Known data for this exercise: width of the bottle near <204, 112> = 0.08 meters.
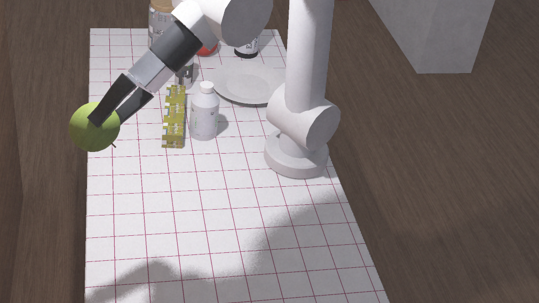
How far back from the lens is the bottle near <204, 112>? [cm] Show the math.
True size ~ 8.0 cm (as stated)
Edges: (190, 109), (218, 112)
Size in pixels = sqrt((218 - 190)**2 + (112 - 109)**2) = 28 px
Focal length ~ 700 px
Distance = focal length * true size / size in pixels = 700 * 8.0 / 28 = 200.0 cm
